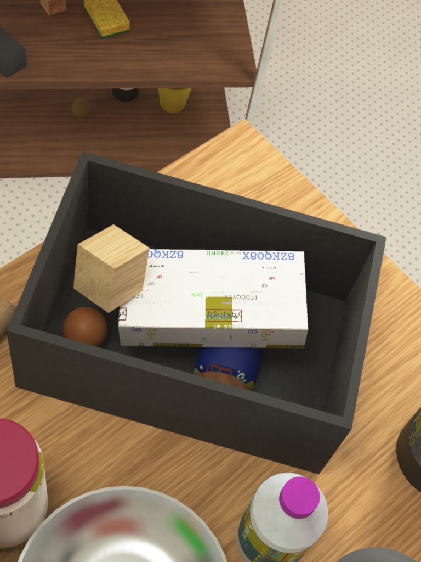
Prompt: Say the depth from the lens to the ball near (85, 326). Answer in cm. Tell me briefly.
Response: It's about 85.6 cm away.

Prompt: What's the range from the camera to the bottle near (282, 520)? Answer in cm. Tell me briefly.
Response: 71.6 cm from the camera.

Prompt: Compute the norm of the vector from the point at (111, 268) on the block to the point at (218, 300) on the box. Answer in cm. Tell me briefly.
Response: Straight line: 11.2 cm.

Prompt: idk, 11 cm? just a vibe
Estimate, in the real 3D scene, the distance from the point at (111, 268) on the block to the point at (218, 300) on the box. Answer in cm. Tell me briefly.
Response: Just about 11.2 cm.

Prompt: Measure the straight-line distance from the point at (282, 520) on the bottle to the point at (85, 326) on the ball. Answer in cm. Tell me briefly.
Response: Looks like 26.7 cm.

